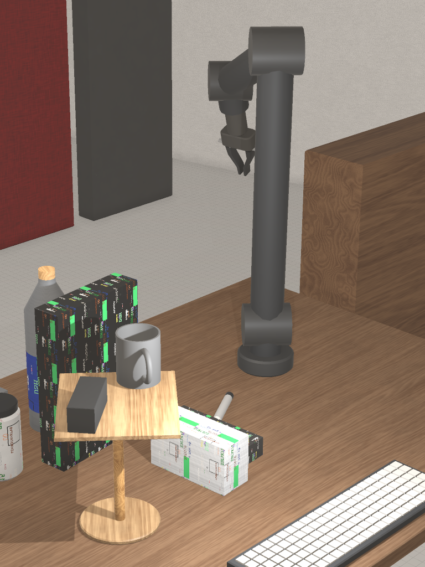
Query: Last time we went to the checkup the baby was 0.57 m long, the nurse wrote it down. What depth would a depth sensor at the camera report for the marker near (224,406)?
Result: 2.48 m.
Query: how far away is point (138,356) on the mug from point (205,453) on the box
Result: Close to 0.25 m.
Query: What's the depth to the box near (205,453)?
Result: 2.21 m, roughly.
